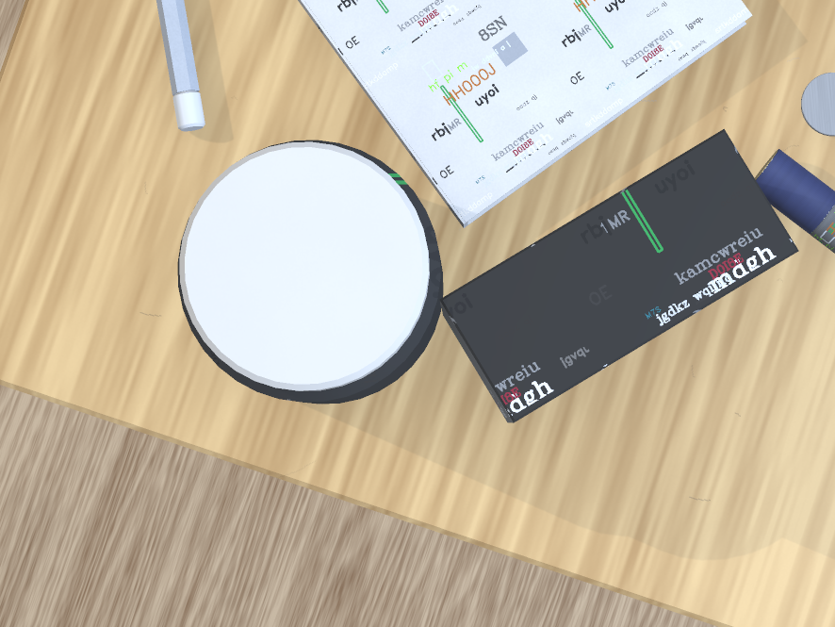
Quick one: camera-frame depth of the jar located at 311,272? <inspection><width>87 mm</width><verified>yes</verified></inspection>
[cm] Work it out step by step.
True size = 8.7 cm, as given
Opposite edges: (178, 278), (441, 266)
Size in pixels = √((441 − 178)² + (278 − 266)²) = 263 px
Focal length ≈ 1780 px
Distance = focal length × true size / size in pixels = 1780 × 8.7 / 263 = 58.9 cm
